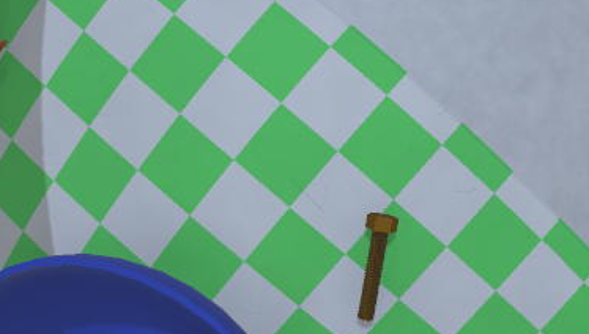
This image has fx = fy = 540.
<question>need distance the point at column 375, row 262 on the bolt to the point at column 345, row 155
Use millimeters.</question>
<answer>~50 millimeters.</answer>
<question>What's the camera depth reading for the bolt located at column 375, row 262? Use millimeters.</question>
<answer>~236 millimeters.</answer>
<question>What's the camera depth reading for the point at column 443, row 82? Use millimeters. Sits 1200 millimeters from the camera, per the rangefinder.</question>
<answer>1200 millimeters.</answer>
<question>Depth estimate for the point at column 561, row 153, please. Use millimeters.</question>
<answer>~1183 millimeters.</answer>
